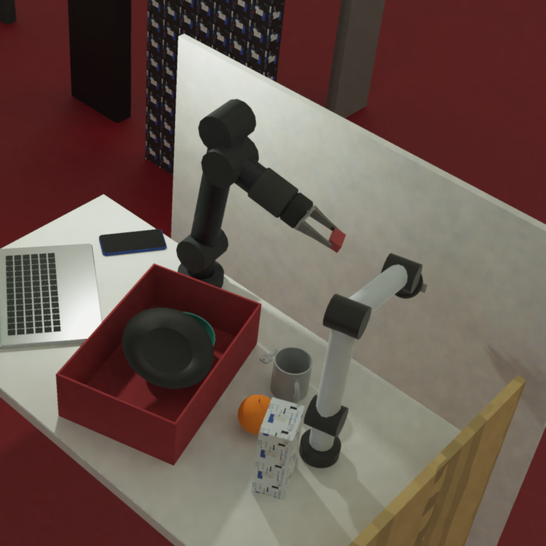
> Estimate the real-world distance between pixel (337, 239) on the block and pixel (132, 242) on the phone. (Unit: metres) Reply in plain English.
It's about 0.61m.
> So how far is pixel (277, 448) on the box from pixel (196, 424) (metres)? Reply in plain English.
It's about 0.24m.
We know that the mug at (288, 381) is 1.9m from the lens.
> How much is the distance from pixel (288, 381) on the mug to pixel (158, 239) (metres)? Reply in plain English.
I get 0.54m.
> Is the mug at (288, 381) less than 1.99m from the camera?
yes
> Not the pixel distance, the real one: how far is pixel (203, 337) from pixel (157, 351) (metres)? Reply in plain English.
I get 0.1m.
